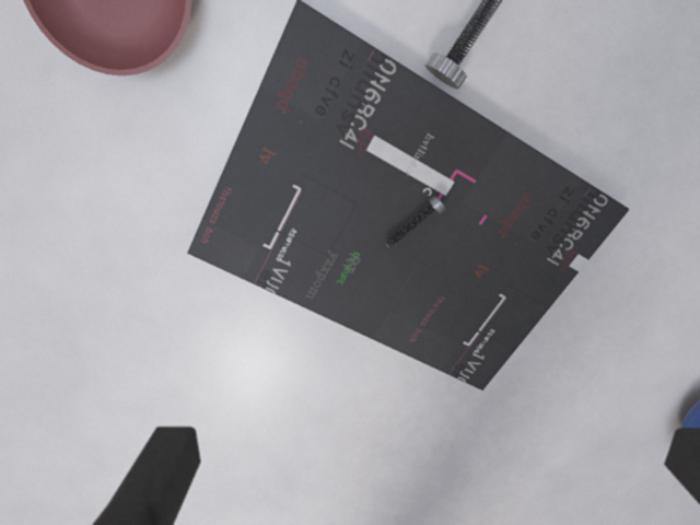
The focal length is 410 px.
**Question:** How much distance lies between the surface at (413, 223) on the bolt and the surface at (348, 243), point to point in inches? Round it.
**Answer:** 2in

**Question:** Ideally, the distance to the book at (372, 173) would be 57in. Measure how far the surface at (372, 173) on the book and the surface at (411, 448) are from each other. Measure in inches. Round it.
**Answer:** 10in

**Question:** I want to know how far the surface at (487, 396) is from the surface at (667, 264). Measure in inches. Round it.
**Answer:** 6in

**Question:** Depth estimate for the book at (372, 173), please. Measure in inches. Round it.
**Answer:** 10in

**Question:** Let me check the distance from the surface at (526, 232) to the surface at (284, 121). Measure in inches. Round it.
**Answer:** 7in

